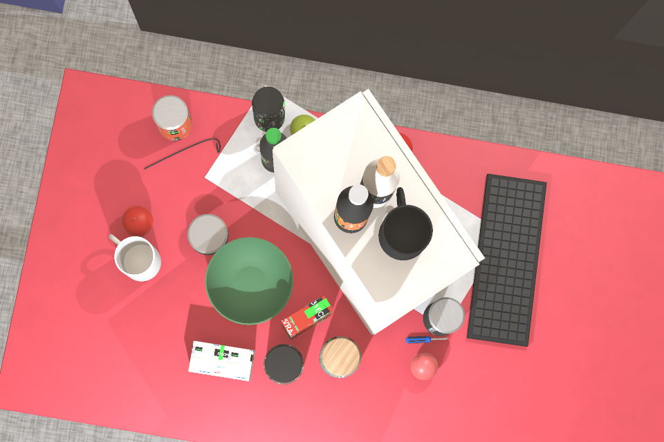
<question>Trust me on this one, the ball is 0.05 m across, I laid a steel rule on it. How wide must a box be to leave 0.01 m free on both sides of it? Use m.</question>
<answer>0.07</answer>
